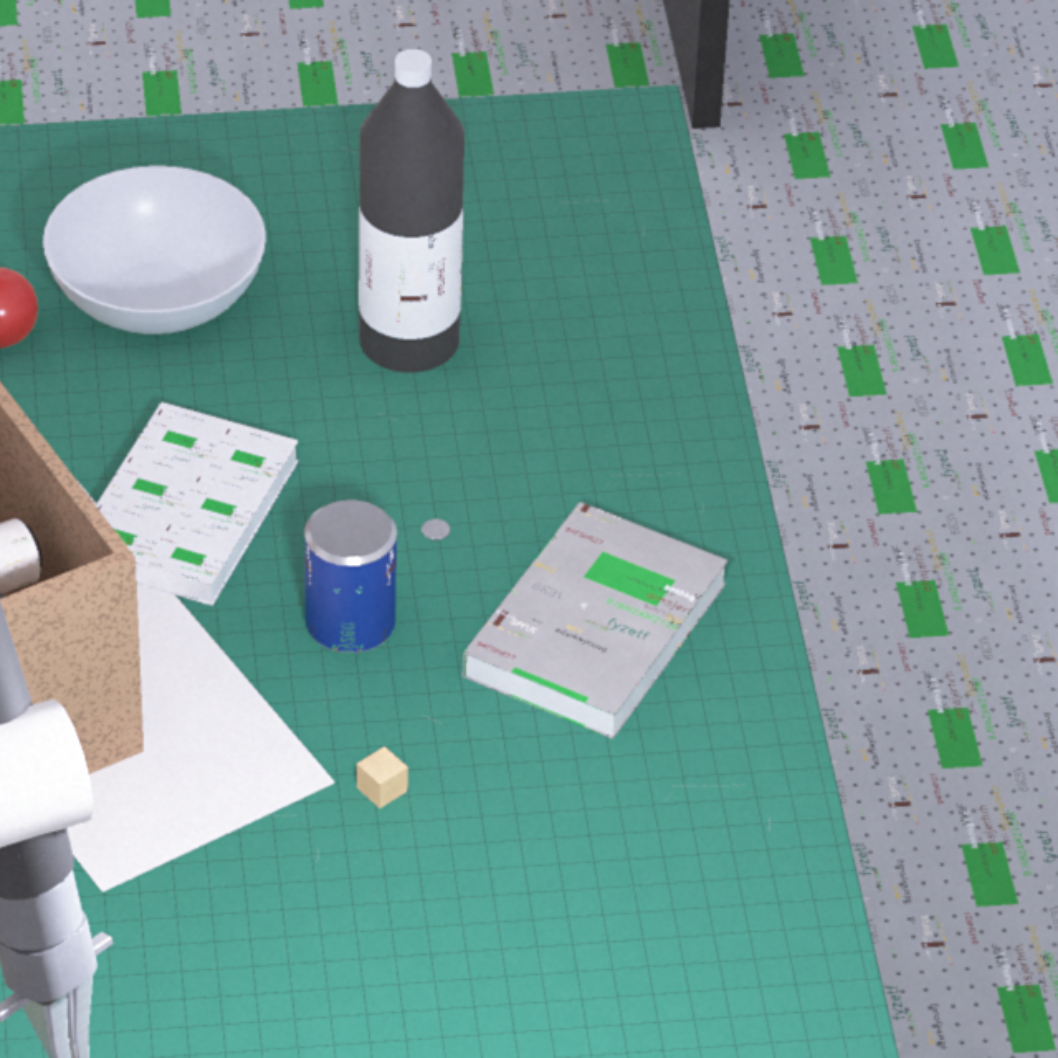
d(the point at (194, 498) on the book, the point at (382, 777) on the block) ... 0.35 meters
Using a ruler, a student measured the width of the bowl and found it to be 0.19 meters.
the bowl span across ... 0.19 meters
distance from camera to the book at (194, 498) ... 3.86 meters
